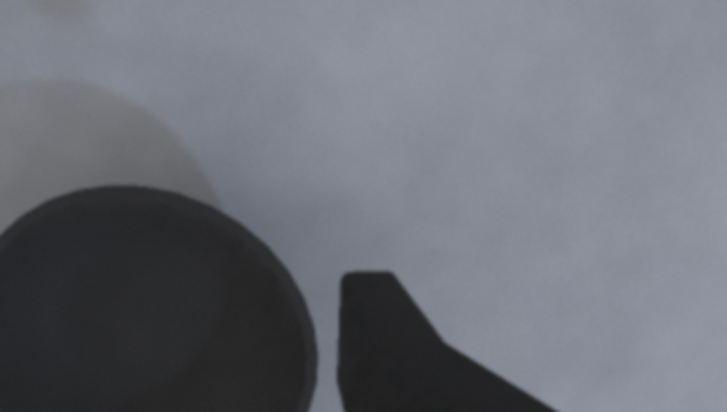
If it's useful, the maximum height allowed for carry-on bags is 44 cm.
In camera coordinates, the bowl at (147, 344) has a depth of 19 cm.
